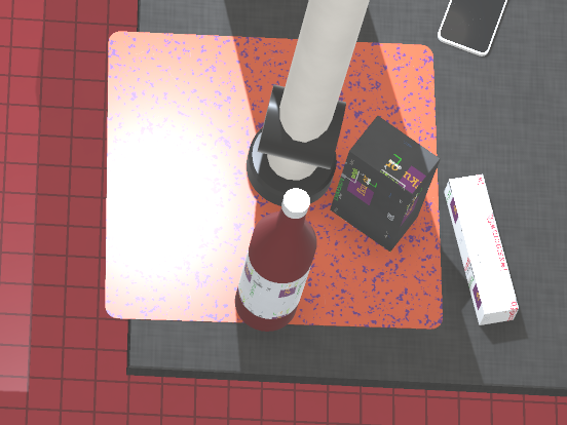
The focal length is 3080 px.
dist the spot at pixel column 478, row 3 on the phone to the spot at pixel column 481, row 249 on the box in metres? approx. 0.36 m
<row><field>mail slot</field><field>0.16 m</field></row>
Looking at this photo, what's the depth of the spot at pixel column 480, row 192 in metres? approx. 3.78 m
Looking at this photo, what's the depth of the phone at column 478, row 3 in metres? approx. 3.92 m
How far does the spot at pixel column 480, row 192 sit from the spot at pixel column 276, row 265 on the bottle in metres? approx. 0.36 m
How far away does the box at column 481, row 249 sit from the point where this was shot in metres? approx. 3.75 m
